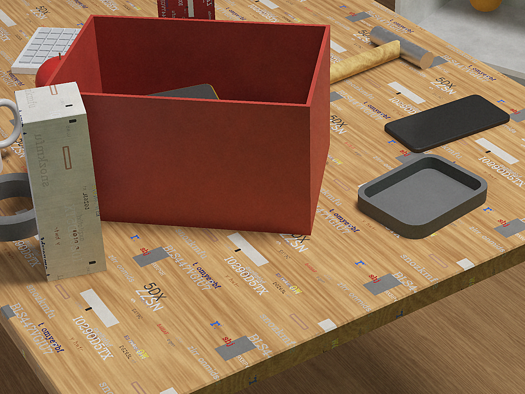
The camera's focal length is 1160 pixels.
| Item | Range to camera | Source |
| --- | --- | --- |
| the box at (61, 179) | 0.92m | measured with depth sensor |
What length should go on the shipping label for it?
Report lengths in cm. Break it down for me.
Depth ≈ 92.0 cm (from the question)
Edges: (47, 86), (79, 275)
Apparent size = √((79 - 47)² + (275 - 86)²) = 192 px
True size = depth × apparent size / focal length = 92.0 × 192 / 1160 = 15.2 cm
